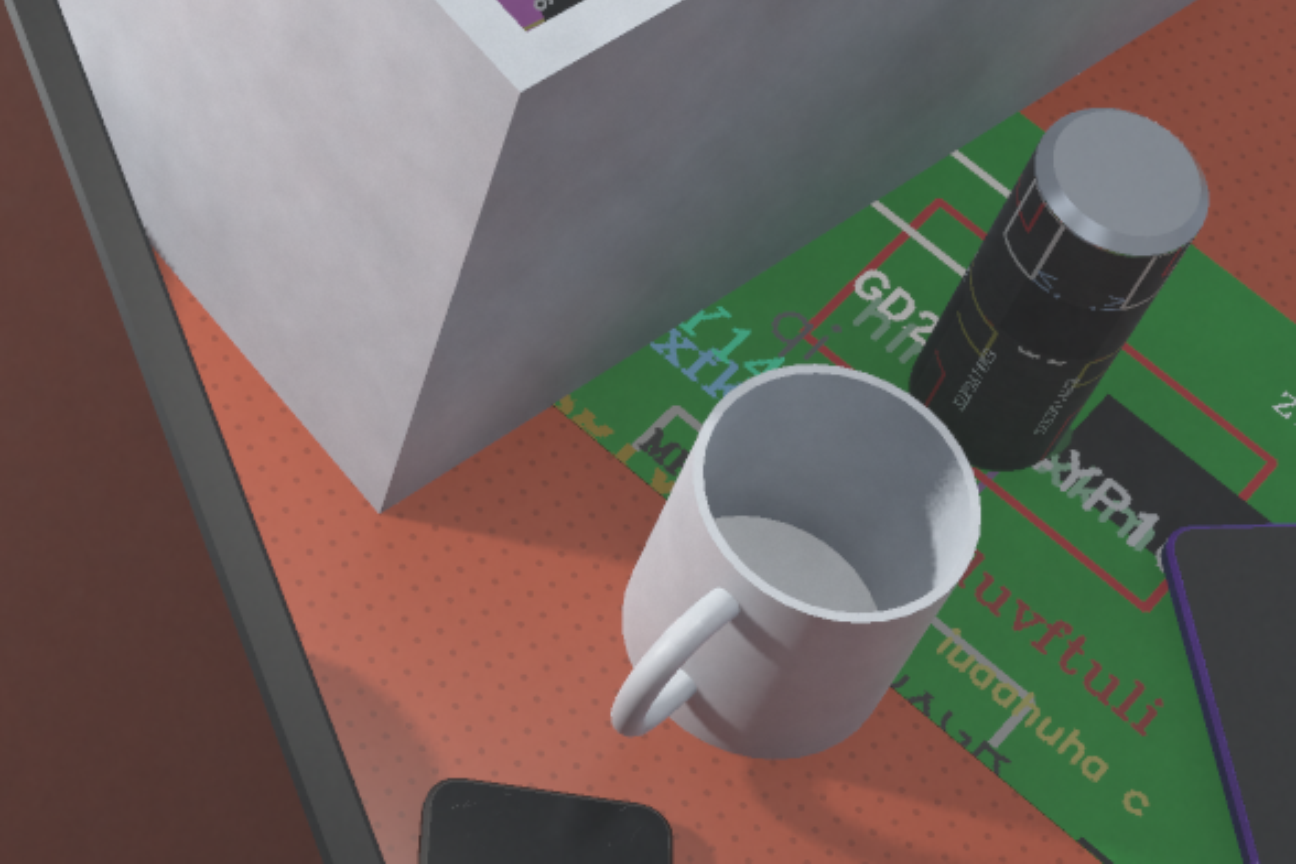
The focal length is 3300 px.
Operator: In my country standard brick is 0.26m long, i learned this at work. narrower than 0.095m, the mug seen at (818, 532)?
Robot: Yes.
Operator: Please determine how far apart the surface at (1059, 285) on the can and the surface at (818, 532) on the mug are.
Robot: Looks like 0.115m.
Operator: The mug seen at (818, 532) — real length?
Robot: 0.121m, roughly.
